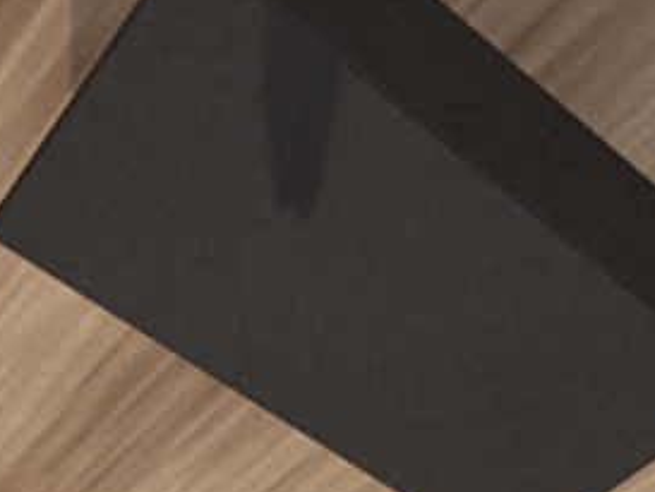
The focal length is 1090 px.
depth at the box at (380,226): 12.3 centimeters.
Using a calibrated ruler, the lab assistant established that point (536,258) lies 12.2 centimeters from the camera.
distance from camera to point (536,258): 12.2 centimeters.
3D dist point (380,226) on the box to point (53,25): 5.8 centimeters.
